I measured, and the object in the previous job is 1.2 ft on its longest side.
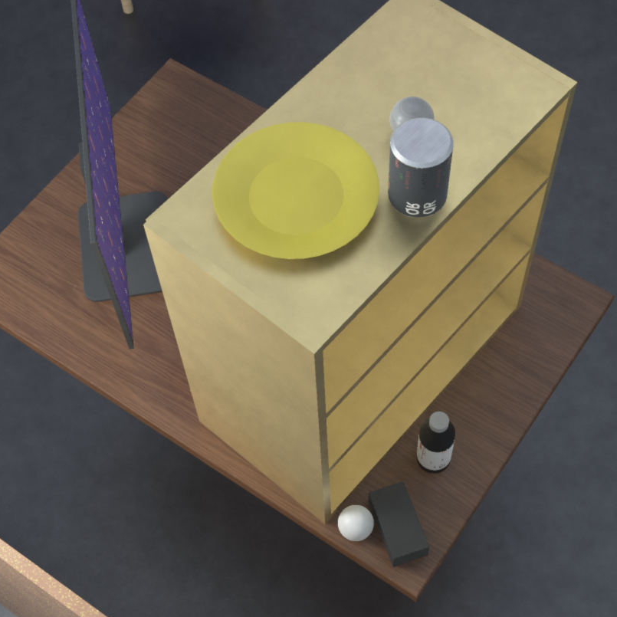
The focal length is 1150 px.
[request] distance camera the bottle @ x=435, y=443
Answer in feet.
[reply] 5.9 ft
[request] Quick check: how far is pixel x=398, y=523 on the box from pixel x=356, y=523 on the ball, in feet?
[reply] 0.2 ft
